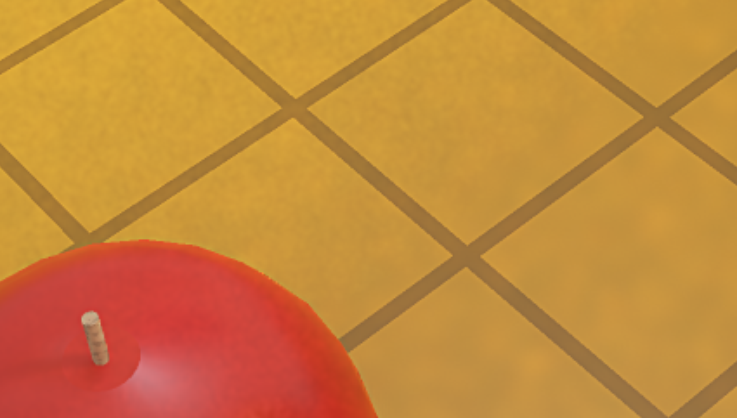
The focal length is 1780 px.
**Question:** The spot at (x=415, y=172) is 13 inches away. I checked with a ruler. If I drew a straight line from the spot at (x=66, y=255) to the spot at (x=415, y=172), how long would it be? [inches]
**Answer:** I get 3.8 inches.

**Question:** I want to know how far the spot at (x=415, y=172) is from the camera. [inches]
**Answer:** Using the given value, 13 inches.

